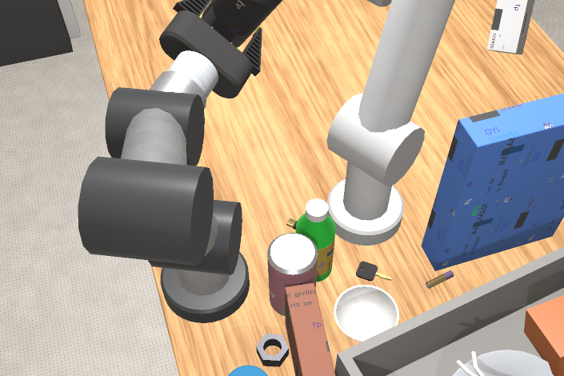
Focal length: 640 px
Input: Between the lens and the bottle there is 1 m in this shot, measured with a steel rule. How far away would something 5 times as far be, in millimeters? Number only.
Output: 5000
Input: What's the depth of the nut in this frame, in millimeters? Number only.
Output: 1021
